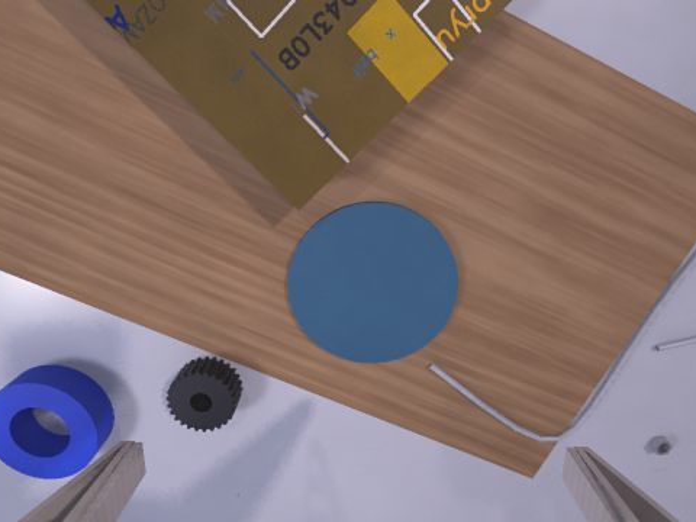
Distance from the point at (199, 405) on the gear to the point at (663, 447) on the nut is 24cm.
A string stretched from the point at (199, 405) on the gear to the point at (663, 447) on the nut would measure 24cm.
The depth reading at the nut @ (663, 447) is 24.6cm.
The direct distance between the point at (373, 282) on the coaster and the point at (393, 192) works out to 4.2cm.
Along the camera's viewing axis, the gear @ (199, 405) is 23cm out.
